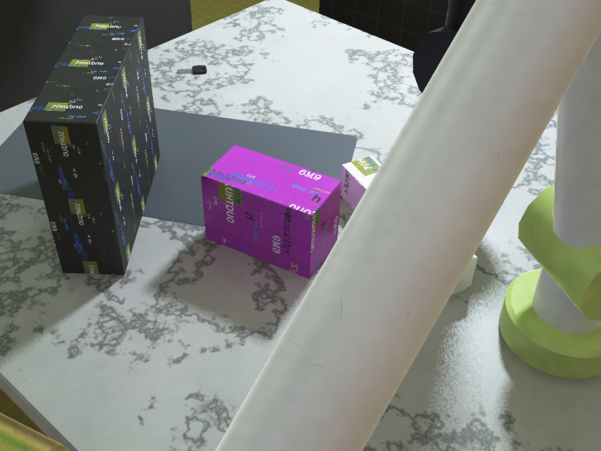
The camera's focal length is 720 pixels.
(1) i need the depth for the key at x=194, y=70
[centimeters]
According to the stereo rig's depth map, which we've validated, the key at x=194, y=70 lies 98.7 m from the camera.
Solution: Roughly 98.7 cm. The 98.7 m figure must have the wrong number or unit.
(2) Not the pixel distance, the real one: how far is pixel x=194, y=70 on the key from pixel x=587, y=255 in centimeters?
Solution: 62 cm.
